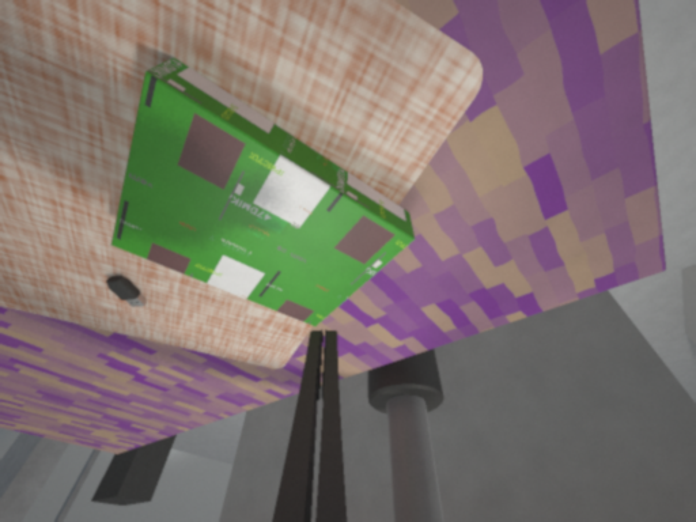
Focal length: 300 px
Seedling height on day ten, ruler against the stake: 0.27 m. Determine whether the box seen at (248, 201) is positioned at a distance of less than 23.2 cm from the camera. Yes
